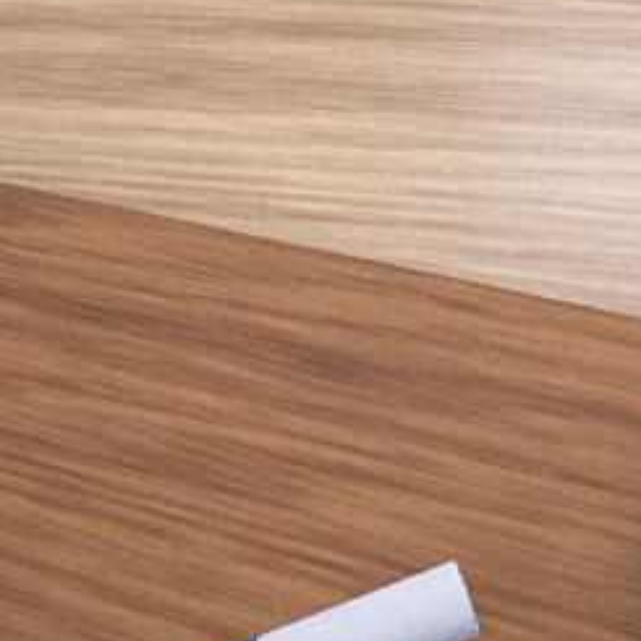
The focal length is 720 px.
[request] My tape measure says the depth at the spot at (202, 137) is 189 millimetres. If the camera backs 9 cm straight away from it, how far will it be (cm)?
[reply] 27.9 cm.
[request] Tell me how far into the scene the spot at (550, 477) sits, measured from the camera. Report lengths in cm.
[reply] Roughly 13.8 cm.
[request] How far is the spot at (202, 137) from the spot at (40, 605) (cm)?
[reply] Roughly 11.3 cm.
